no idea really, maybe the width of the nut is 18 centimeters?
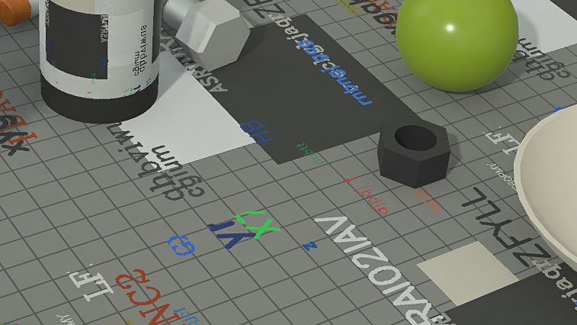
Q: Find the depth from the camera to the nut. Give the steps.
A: Physical span ≈ 3.4 cm
Edges: (378, 145), (448, 158)
Span in the image = √((448 − 378)² + (158 − 145)²) = 71 px
Focal length ≈ 1440 px
Distance = focal length × physical span / span in the image = 1440 × 3.4 / 71 = 69.0 cm
